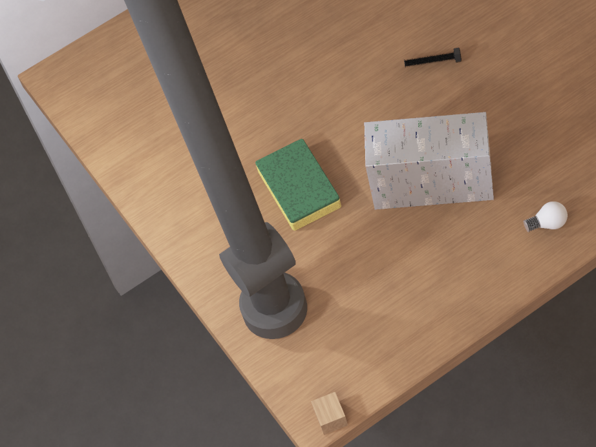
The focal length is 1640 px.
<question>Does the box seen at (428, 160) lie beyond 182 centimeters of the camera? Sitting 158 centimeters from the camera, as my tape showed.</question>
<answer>no</answer>
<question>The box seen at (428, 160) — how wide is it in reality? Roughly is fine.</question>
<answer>12 centimeters</answer>
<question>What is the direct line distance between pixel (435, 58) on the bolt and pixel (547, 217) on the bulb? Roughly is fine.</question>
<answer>24 centimeters</answer>
